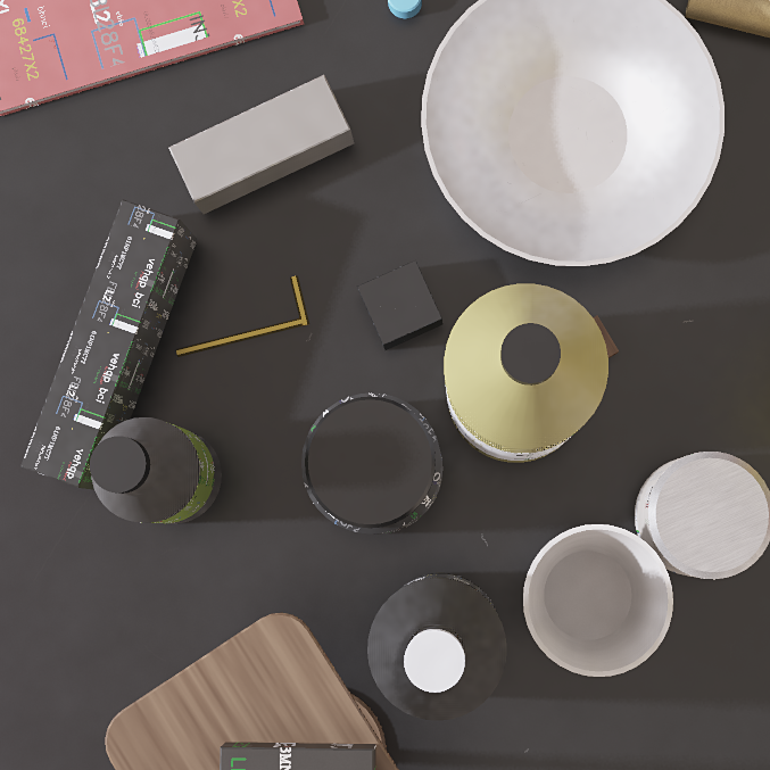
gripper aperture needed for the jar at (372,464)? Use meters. approx. 0.08m
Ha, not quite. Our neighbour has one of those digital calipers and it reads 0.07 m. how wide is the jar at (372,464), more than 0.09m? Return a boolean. false
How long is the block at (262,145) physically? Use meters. approx. 0.09m
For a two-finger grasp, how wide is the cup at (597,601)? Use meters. approx. 0.07m
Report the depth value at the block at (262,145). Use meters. approx. 1.15m
